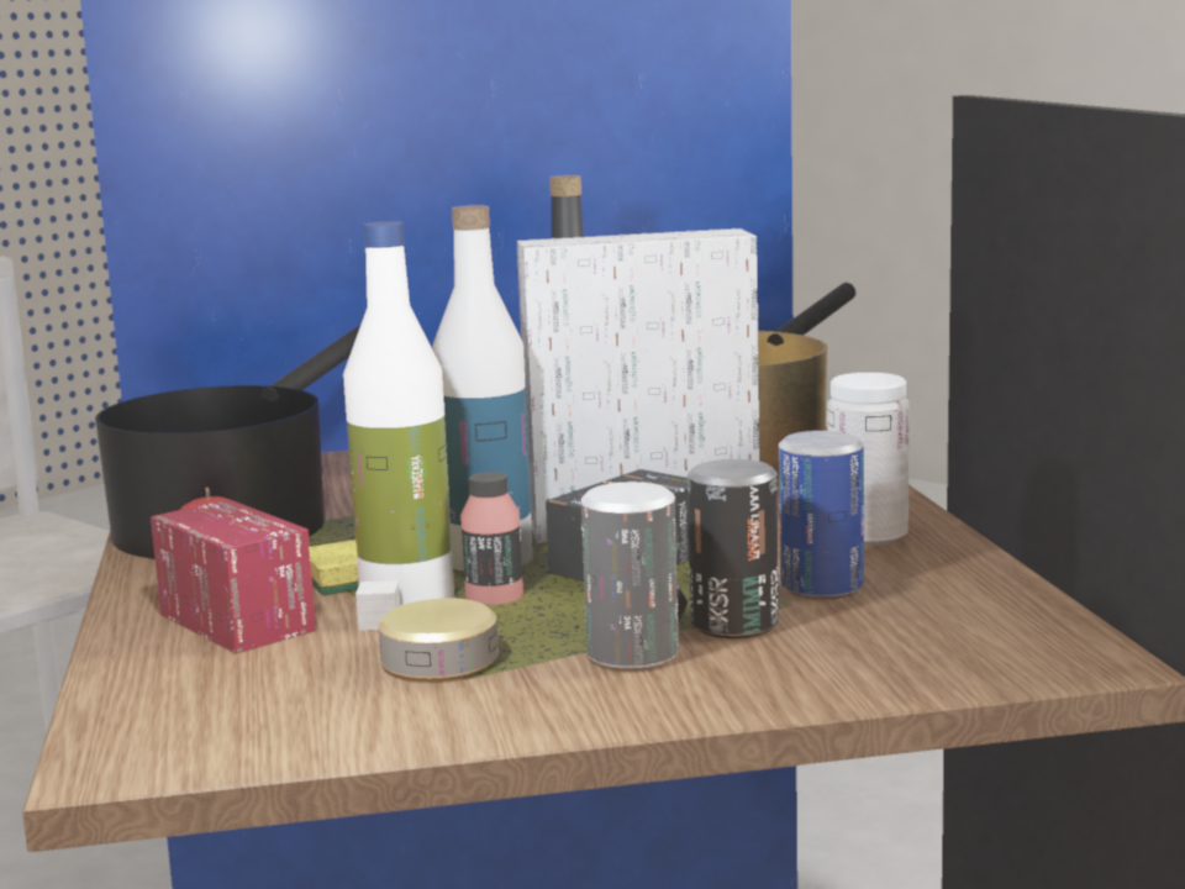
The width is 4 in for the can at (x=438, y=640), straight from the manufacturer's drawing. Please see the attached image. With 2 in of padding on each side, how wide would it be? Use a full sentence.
That comes to 8 in.
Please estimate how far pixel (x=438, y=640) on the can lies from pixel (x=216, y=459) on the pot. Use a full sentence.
Pixel (x=438, y=640) on the can and pixel (x=216, y=459) on the pot are 18 in apart.
